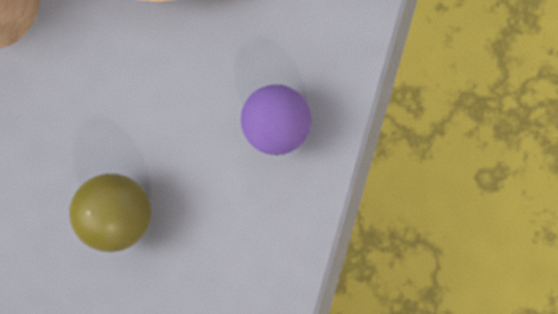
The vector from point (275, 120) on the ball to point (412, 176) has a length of 893 mm.
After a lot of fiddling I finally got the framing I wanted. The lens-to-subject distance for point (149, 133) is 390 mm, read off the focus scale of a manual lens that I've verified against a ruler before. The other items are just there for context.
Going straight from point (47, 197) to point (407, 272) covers 873 mm.
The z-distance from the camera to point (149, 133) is 390 mm.
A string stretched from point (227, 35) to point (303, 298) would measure 141 mm.
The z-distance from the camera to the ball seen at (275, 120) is 333 mm.
